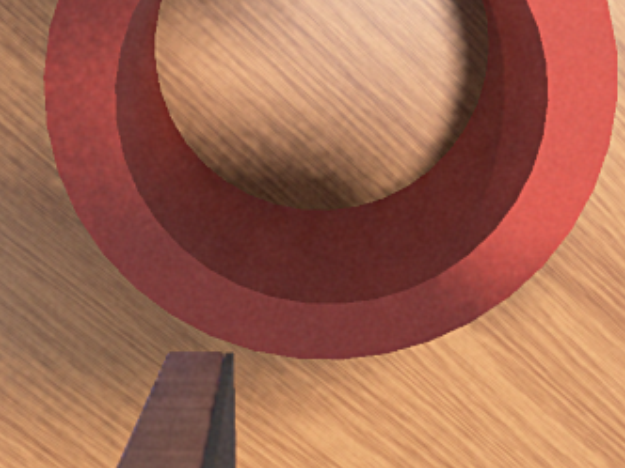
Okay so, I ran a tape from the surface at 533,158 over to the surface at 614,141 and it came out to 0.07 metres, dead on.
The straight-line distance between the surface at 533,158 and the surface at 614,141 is 0.07 metres.
